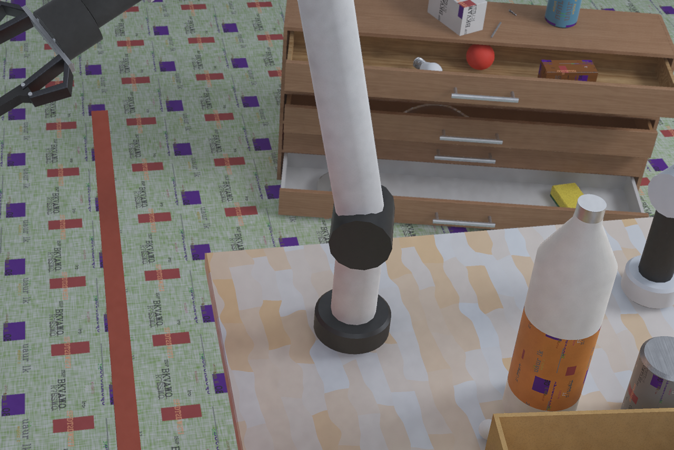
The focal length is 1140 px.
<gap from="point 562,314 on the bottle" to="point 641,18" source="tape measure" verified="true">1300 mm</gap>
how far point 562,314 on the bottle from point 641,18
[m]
1.3m
